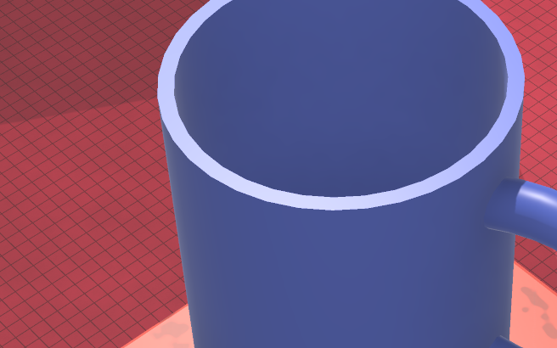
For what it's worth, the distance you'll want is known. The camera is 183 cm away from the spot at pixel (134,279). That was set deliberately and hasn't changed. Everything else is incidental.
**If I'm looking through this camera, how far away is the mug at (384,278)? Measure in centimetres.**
about 39.7 cm

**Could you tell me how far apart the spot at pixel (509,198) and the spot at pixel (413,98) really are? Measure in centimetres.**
about 7.1 cm

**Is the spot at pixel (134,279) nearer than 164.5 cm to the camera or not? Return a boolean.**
false

